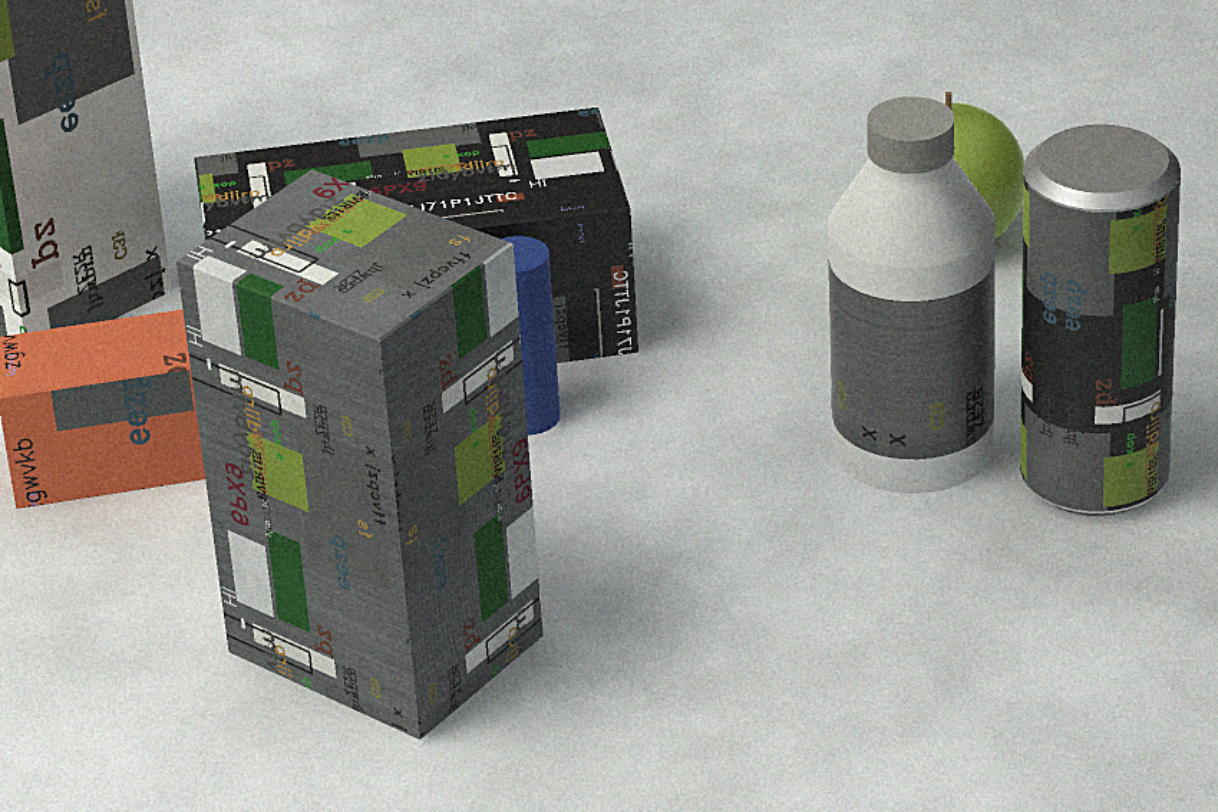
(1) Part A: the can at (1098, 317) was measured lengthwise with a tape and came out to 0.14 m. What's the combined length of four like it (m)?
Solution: 0.56 m
